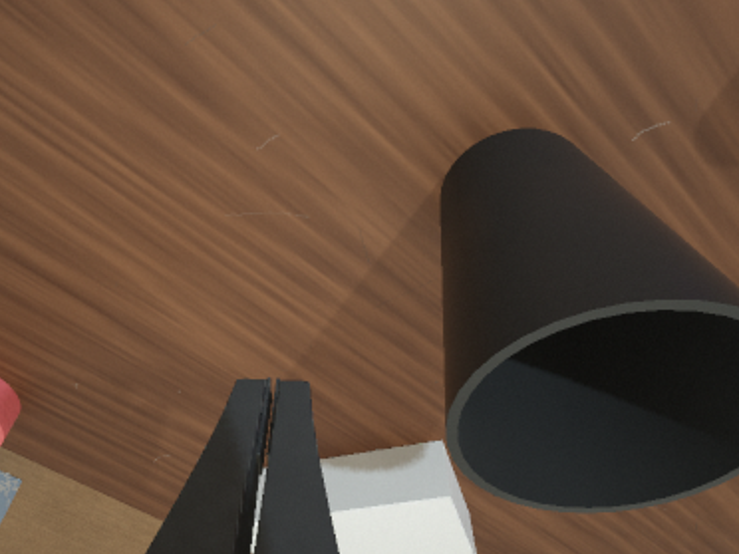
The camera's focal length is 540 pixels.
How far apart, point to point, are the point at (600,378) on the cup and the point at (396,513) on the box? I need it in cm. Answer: 17.4cm
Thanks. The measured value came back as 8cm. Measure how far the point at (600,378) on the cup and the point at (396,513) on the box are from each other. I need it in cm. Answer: 8cm
